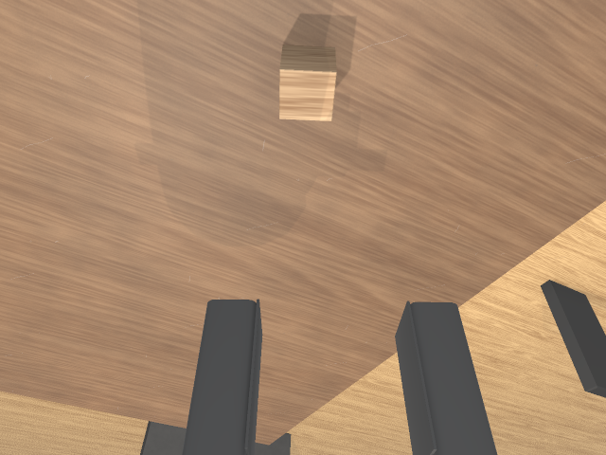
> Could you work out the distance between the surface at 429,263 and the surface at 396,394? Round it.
2.06 m
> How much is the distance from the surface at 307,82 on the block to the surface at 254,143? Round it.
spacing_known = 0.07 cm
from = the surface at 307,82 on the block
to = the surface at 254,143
About 0.07 m, going by the photo. Is 0.07 cm a typo?
